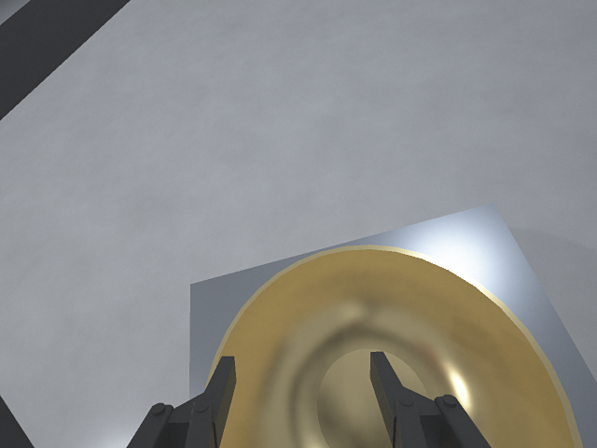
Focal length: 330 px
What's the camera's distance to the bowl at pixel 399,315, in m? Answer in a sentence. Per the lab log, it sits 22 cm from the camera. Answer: The depth of the bowl at pixel 399,315 is 0.22 m.
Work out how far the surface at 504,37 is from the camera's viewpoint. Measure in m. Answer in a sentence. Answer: Relative to the camera, the surface at 504,37 sits at a depth of 0.331 m.
